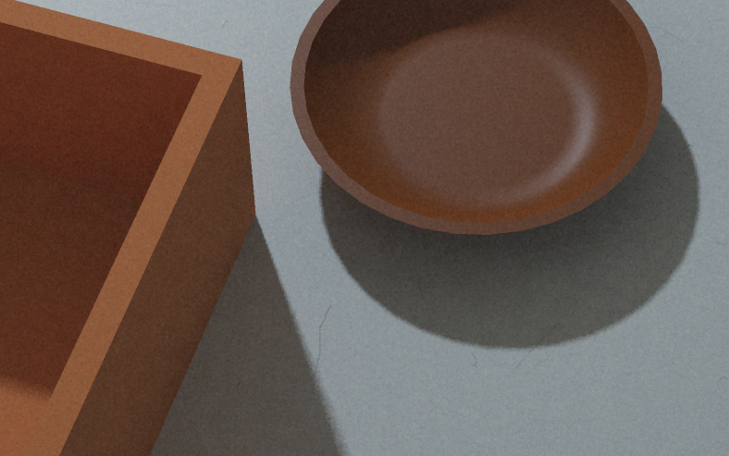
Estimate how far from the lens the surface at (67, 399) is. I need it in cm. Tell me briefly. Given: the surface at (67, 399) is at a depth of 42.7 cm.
The scene depth at the surface at (67, 399) is 42.7 centimetres.

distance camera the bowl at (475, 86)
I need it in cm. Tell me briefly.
The depth of the bowl at (475, 86) is 51.4 centimetres.

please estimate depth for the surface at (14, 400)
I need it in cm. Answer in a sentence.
Relative to the camera, the surface at (14, 400) sits at a depth of 47.8 centimetres.

